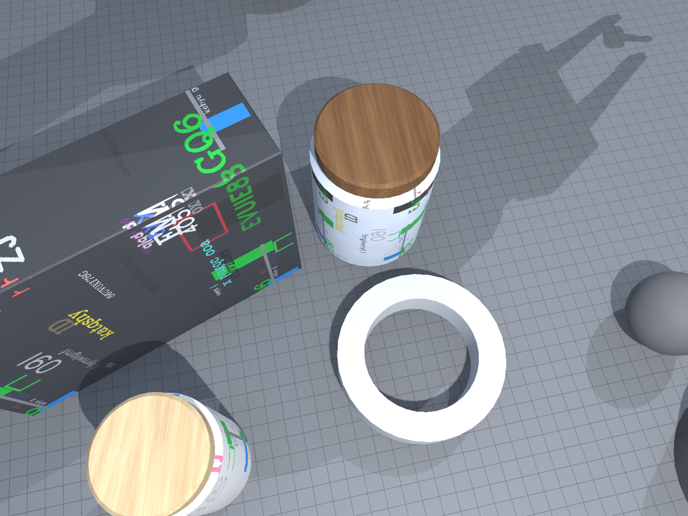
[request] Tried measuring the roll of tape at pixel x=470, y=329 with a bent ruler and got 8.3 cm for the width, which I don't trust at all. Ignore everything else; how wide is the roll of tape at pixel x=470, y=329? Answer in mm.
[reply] 112
